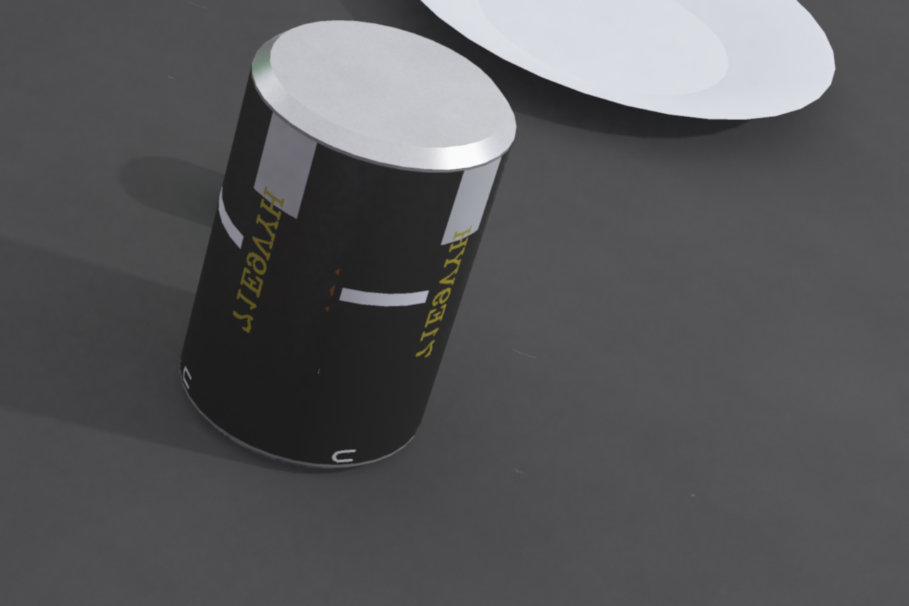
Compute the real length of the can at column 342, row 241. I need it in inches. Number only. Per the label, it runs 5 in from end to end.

5

